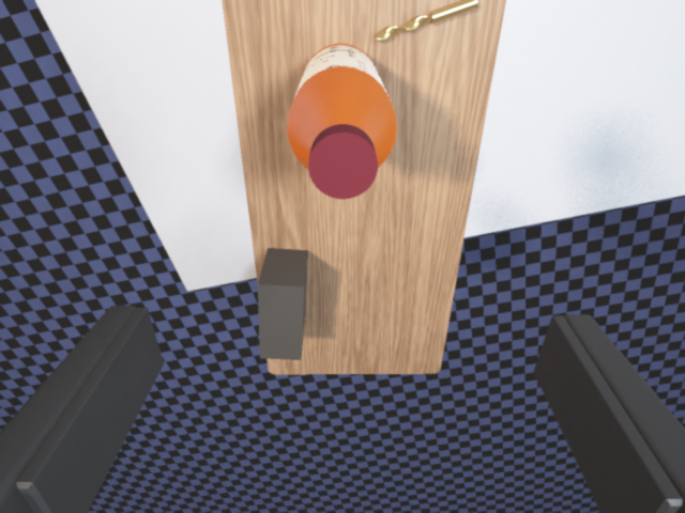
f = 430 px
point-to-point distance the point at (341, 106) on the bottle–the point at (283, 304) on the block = 21.5 cm
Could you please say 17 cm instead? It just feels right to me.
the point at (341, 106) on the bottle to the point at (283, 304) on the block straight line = 21.5 cm
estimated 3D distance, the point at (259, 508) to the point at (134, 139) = 245.4 cm
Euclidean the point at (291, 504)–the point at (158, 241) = 167.7 cm
